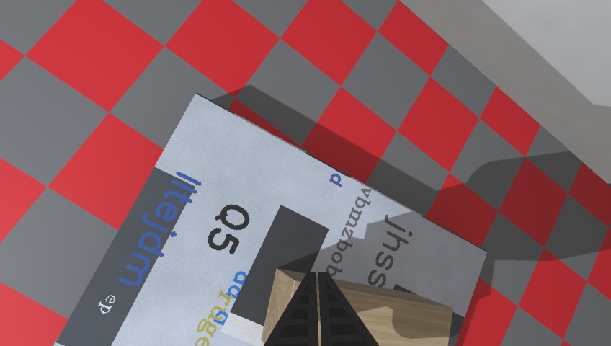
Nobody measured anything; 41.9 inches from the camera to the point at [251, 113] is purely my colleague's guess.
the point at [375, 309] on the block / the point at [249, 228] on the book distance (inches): 2.7
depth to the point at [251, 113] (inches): 8.7
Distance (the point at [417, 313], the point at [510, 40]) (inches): 24.4
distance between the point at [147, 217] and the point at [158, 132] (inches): 2
